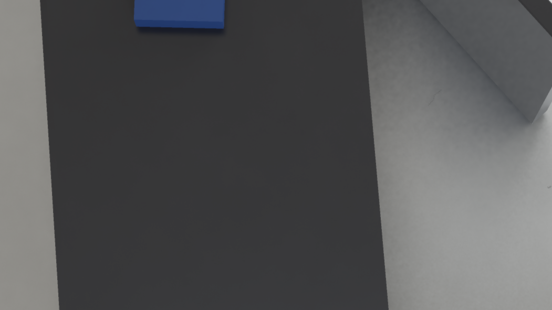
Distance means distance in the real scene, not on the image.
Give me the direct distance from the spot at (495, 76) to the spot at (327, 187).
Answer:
0.9 feet or so.
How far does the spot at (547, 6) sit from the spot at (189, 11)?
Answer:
Around 0.7 feet.
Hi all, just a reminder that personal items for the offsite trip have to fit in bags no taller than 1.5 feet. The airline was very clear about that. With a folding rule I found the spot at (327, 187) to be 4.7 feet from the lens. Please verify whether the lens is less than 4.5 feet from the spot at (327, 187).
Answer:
No
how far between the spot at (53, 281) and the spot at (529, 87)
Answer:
Straight line: 1.3 feet.
